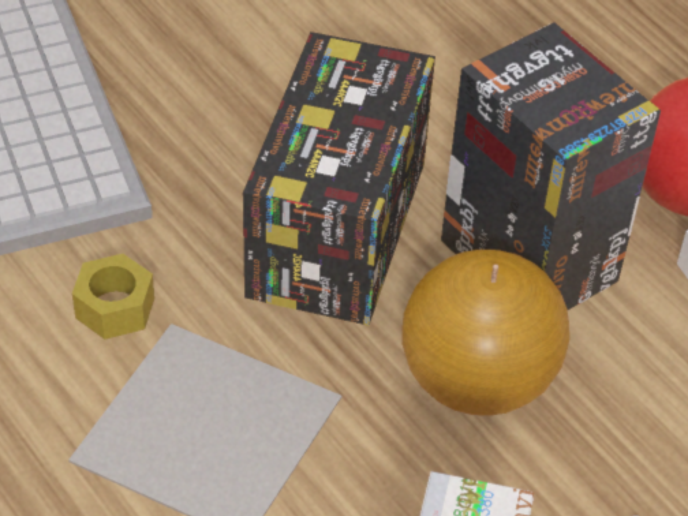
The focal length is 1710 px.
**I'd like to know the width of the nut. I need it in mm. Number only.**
43

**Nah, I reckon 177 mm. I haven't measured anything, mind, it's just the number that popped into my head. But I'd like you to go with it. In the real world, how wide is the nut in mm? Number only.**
43

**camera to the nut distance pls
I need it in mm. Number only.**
922

